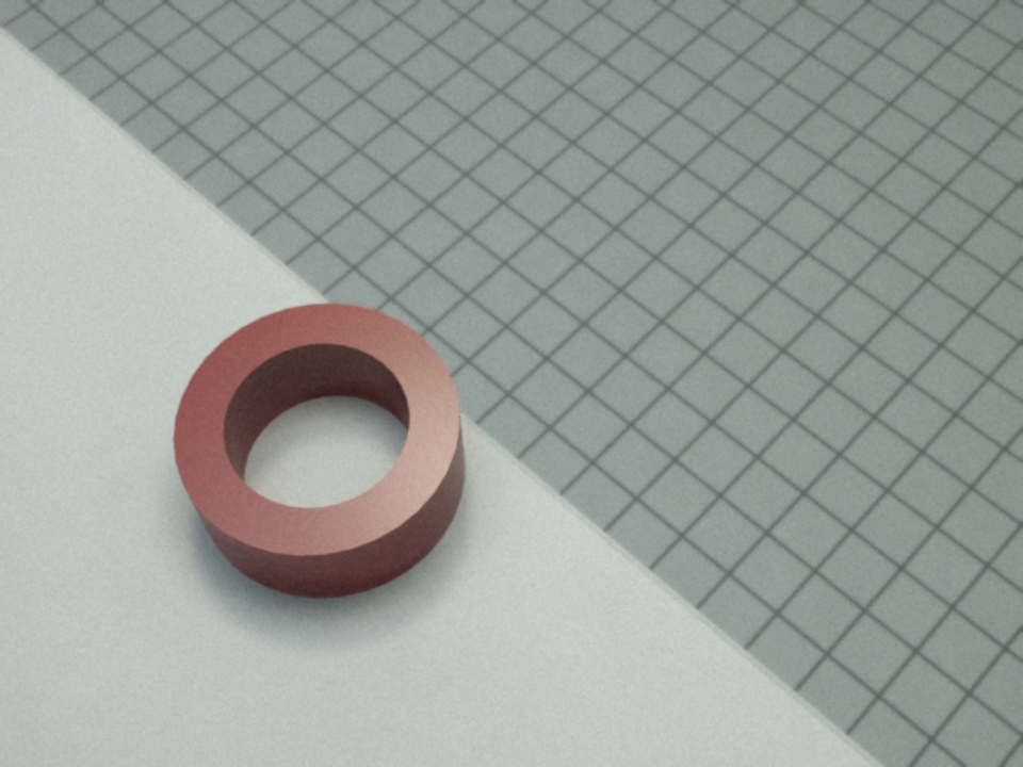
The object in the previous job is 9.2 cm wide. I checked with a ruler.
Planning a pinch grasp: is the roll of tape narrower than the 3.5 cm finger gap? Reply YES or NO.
NO
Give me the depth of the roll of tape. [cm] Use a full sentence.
The distance between the lens and the roll of tape is 25.3 cm.
